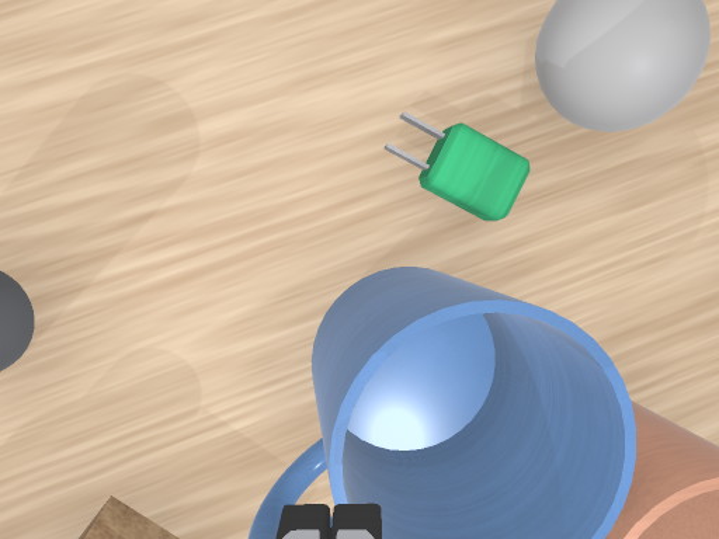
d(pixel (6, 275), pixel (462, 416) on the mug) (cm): 17.8
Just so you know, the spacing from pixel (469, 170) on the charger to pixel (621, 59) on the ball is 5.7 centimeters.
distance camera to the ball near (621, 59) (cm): 17.3
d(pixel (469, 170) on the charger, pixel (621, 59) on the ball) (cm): 5.7
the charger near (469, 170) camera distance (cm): 20
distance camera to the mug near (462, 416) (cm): 22.6
